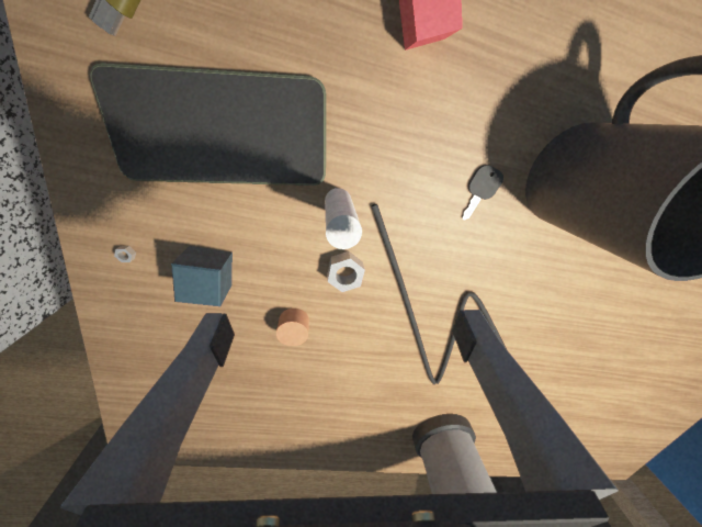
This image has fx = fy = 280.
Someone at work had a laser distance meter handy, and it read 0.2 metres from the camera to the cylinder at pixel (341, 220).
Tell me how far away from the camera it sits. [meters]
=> It's 0.2 metres away.
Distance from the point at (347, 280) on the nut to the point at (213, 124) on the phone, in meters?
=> 0.187 metres
